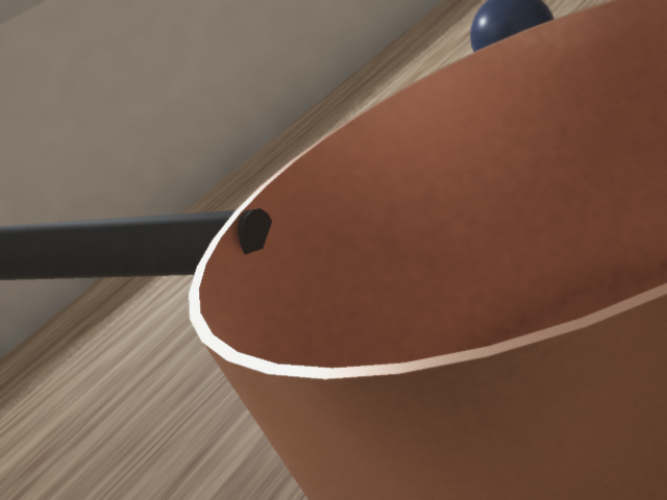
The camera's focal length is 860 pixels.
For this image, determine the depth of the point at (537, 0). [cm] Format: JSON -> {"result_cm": 62.2}
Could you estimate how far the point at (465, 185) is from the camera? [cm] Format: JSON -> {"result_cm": 34}
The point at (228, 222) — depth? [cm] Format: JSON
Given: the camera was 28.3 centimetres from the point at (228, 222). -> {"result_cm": 28.3}
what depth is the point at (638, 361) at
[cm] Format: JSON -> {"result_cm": 14.9}
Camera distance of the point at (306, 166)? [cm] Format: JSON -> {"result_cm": 31.2}
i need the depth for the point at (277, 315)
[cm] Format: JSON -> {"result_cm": 28.9}
